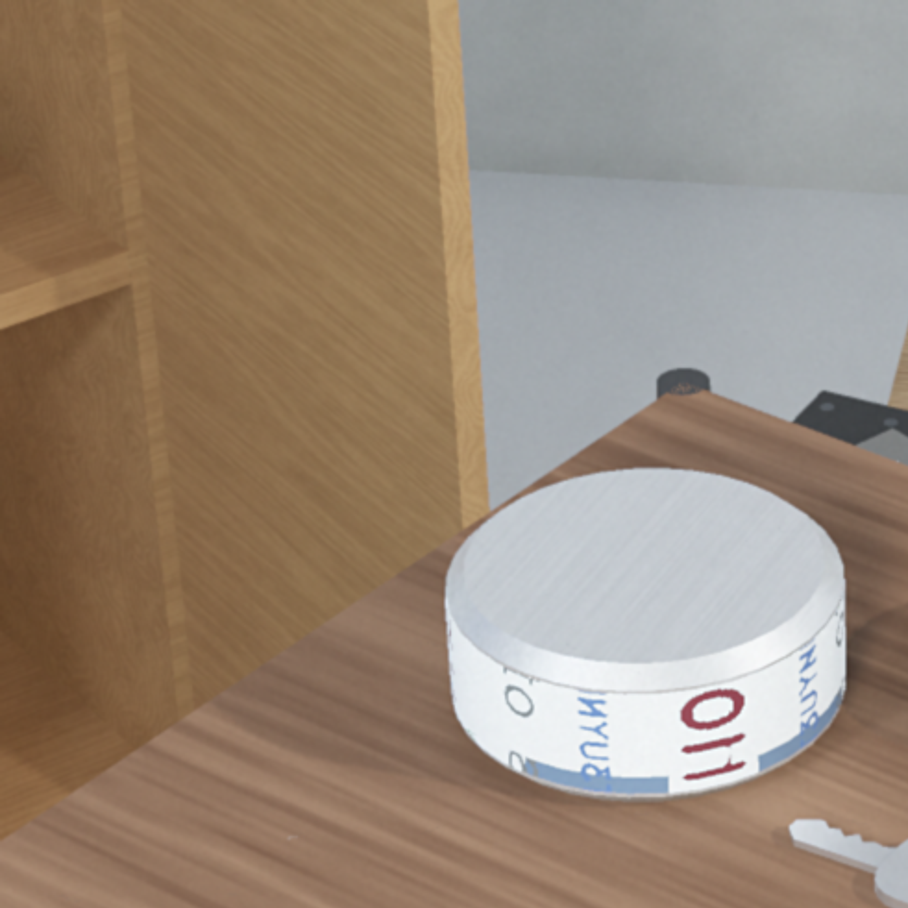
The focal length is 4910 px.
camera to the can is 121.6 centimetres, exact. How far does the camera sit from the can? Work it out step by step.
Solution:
Depth = 121.6 cm (your figure)
No estimate is needed, so the answer is 121.6 cm.
